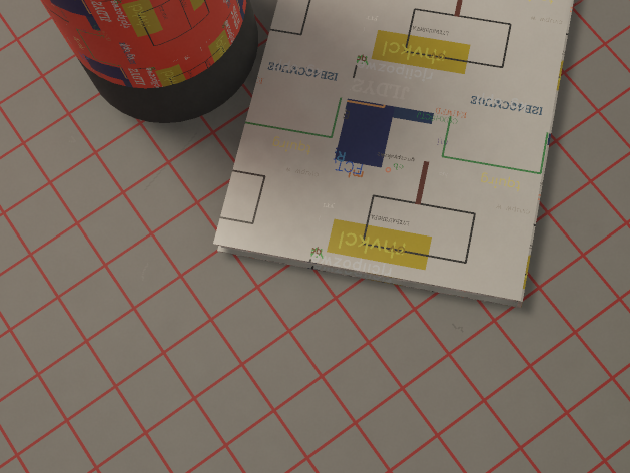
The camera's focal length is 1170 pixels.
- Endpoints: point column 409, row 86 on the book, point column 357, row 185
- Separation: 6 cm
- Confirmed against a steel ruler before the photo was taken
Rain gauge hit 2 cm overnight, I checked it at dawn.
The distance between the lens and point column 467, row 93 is 59 cm.
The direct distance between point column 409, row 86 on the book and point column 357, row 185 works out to 6 cm.
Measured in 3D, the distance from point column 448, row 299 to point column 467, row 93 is 11 cm.
